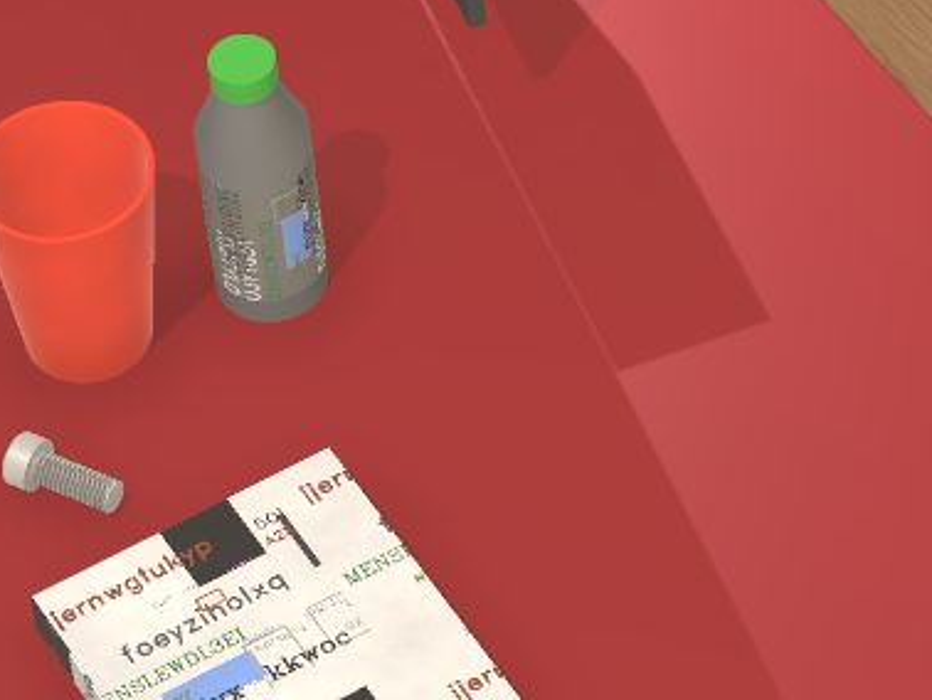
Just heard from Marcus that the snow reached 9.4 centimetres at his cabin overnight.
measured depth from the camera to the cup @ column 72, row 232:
311 centimetres
